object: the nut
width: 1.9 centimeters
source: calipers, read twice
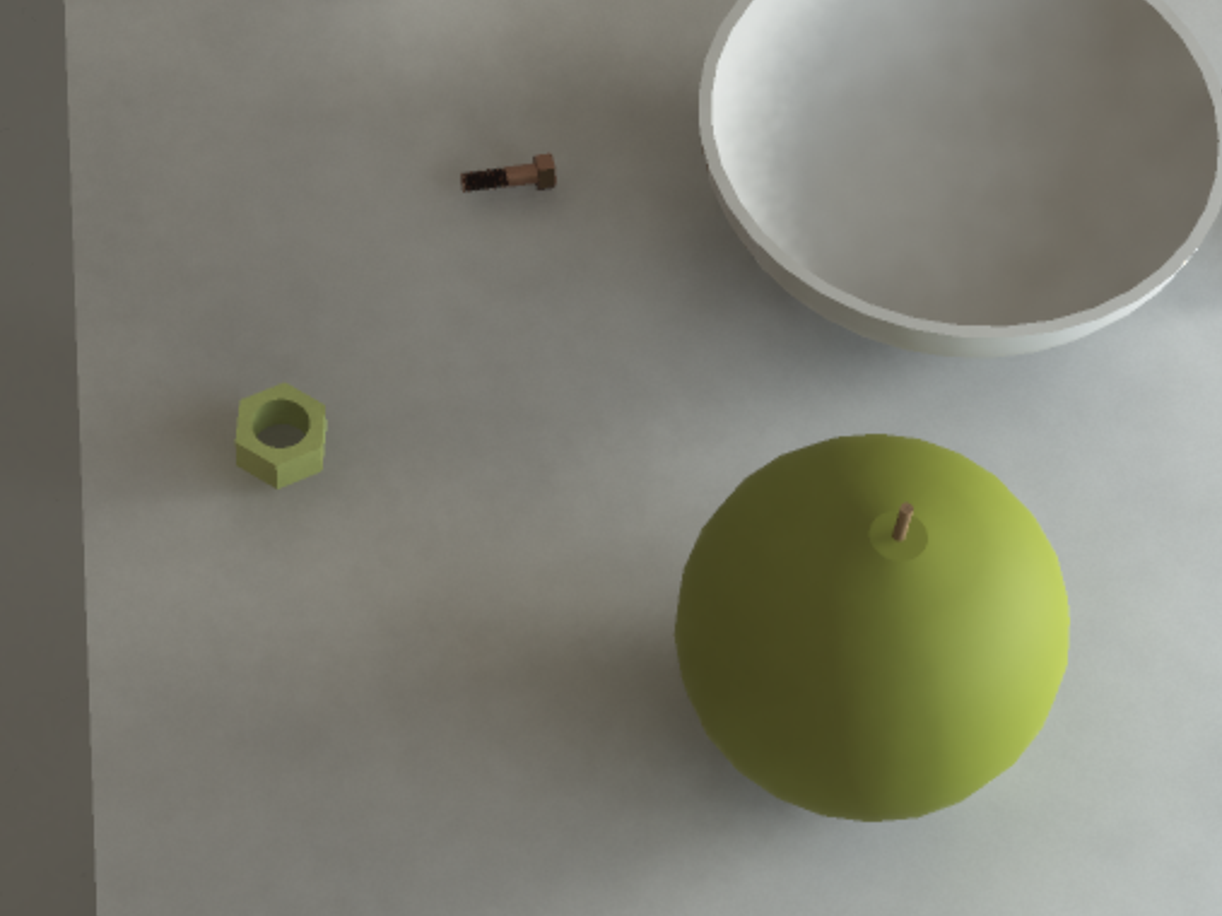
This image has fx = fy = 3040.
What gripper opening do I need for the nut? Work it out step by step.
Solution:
True size = 1.9 cm (from the question)
There's nothing to calculate: the width is 1.9 cm.
